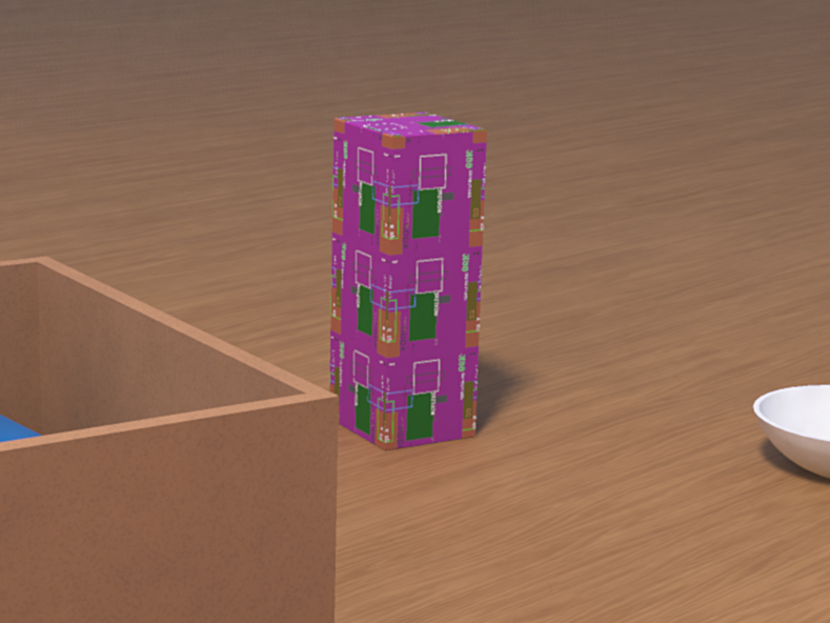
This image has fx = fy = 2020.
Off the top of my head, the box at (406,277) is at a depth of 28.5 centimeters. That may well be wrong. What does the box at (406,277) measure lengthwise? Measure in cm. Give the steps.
Depth ≈ 122.0 cm
Edge pixels: (405, 448), (410, 113)
Apparent size = √((410 − 405)² + (448 − 113)²) = 335 px
Physical size = depth × apparent size / focal length = 122.0 × 335 / 2020 = 20.2 cm
